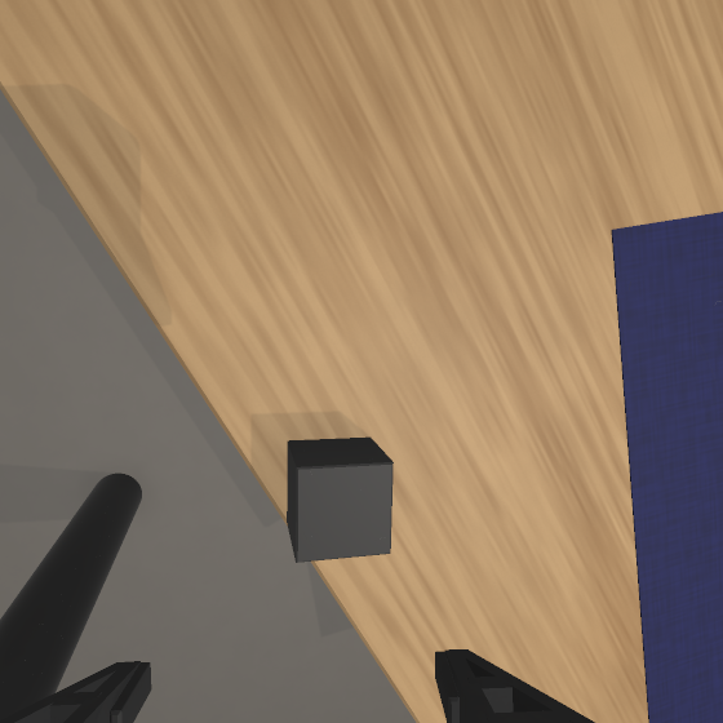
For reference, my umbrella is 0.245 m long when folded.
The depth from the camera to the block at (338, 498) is 0.221 m.
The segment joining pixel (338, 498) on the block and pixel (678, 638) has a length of 0.255 m.
